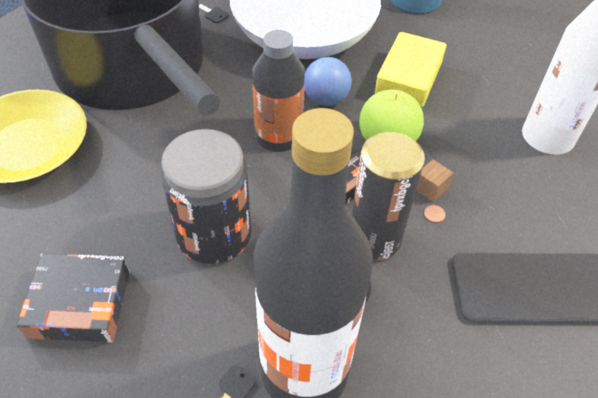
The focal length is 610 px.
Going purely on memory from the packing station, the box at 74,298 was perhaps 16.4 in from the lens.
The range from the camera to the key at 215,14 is 33.3 in.
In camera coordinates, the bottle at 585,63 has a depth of 23.8 in.
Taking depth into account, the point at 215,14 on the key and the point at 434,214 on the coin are 16.8 in apart.
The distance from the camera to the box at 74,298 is 21.5 in.
